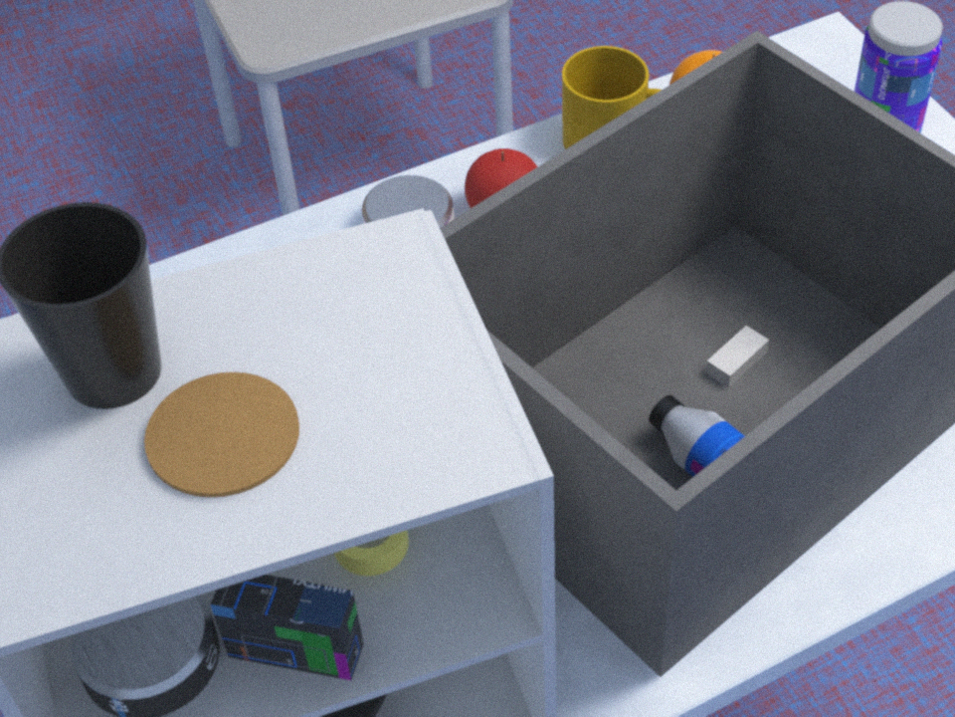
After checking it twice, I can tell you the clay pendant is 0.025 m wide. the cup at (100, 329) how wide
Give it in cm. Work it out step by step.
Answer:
Depth ≈ 81.3 cm
Opposite edges: (35, 339), (149, 267)
Span in the image = sqrt((149 - 35)^2 + (339 - 267)^2) = 135 px
Focal length ≈ 1530 px
True span = depth * span in the image / focal length = 81.3 * 135 / 1530 = 7.2 cm
